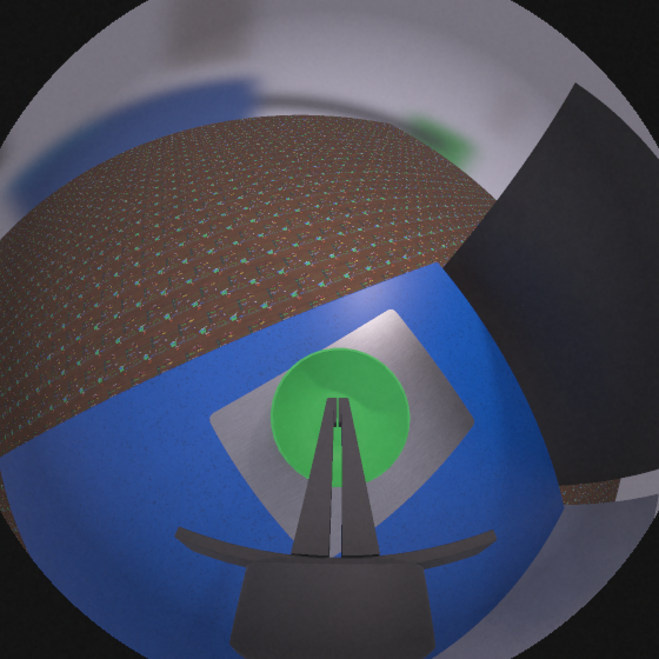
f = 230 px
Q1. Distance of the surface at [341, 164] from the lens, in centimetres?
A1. 212.7 centimetres.

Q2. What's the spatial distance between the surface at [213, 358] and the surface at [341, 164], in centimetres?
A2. 261.5 centimetres.

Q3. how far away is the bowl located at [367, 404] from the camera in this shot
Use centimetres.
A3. 32.7 centimetres.

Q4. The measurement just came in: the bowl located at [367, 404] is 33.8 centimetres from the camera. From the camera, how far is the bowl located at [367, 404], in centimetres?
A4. 33.8 centimetres.

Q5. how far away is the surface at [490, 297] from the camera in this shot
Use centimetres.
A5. 53.5 centimetres.

